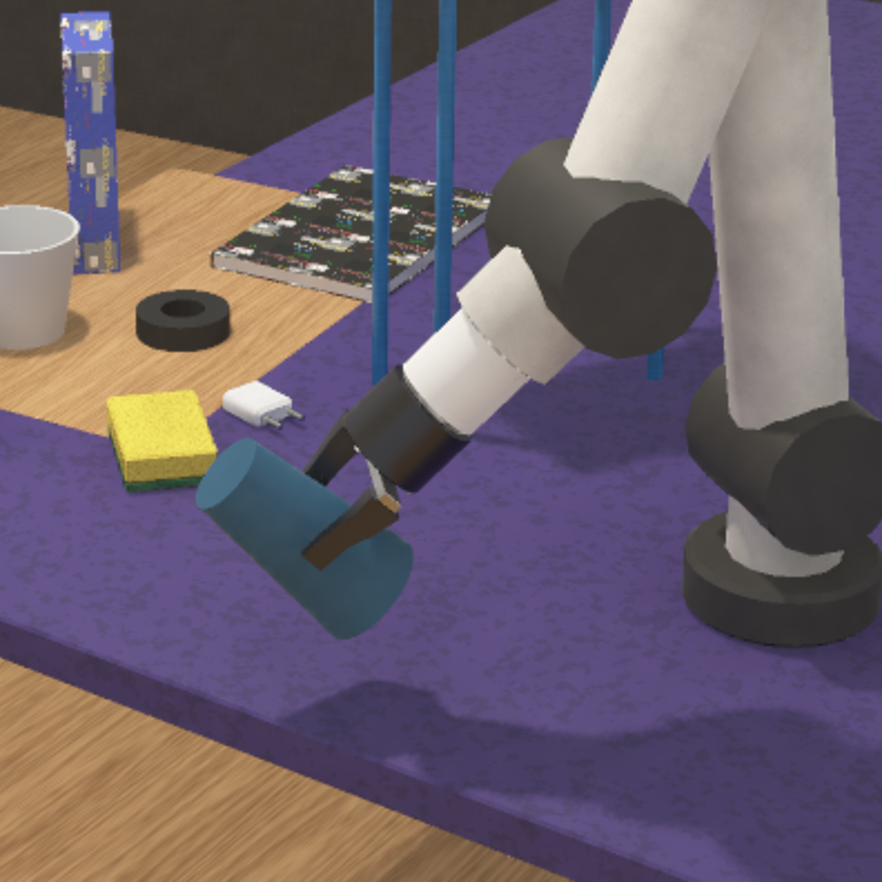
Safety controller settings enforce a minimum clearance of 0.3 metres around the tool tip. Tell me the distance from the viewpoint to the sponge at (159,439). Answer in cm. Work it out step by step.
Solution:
Real size: about 6.4 cm
Opposite edges: (111, 445), (211, 436)
Apparent size = sqrt((211 - 111)^2 + (445 - 436)^2) = 100 px
Focal length: about 2710 px
Depth = focal length * real size / apparent size = 2710 * 6.4 / 100 = 173.4 cm
